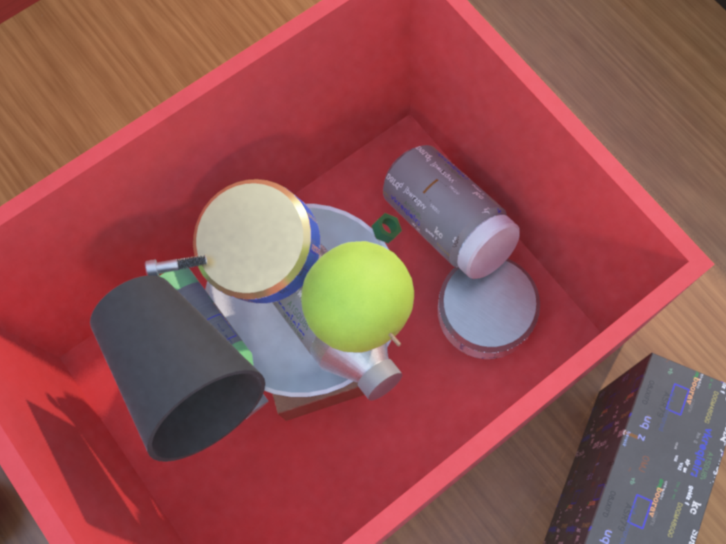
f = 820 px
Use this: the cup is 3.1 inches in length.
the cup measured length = 3.1 inches
